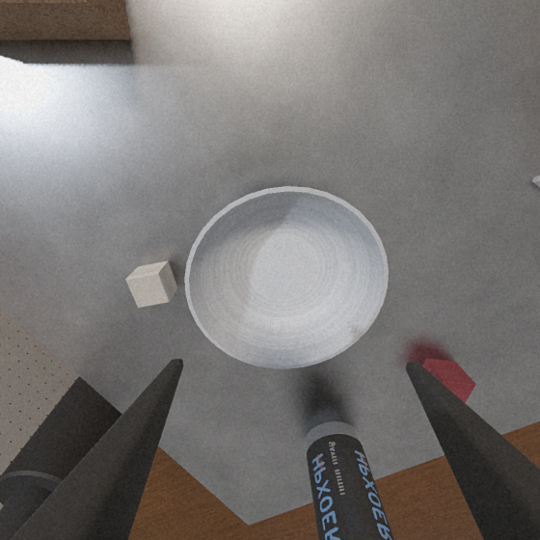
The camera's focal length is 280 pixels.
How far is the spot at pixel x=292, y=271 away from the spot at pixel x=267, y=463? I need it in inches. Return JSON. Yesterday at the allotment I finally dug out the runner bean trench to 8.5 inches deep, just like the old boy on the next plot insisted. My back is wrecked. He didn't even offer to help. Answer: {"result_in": 10.2}
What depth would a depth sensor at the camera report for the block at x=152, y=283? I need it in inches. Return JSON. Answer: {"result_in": 8.5}
